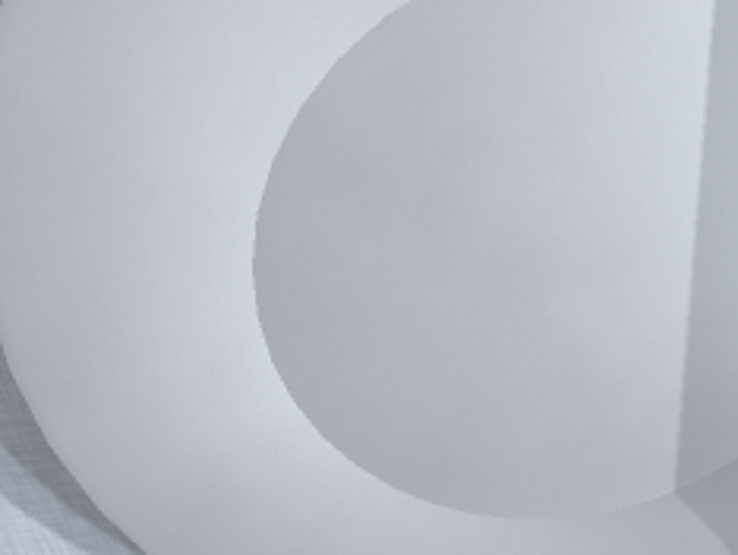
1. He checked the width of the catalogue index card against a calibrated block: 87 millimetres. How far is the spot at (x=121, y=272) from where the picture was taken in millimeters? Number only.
194
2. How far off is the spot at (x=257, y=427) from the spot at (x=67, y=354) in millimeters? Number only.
47
